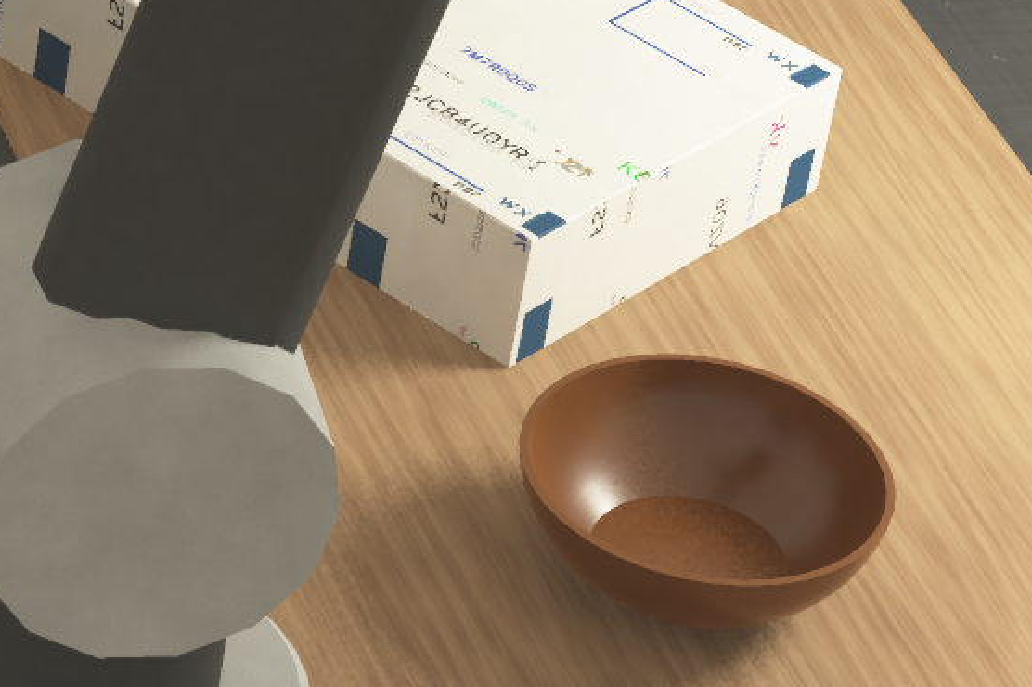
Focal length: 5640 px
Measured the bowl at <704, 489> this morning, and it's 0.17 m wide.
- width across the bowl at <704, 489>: 0.17 m
